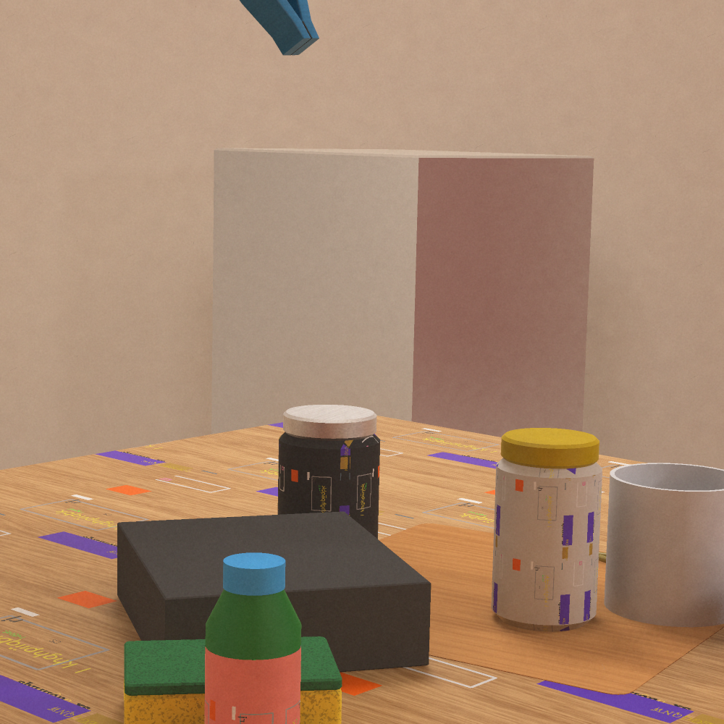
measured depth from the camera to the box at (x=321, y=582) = 94.5 centimetres.
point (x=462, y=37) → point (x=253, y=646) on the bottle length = 284.6 centimetres.
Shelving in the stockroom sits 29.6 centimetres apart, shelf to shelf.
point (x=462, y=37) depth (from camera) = 348.2 centimetres.
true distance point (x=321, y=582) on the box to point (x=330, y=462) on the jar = 21.3 centimetres.
